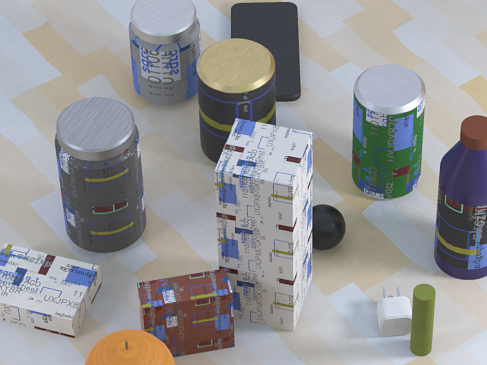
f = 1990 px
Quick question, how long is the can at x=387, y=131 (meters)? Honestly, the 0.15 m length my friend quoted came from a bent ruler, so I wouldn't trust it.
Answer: Roughly 0.13 m.
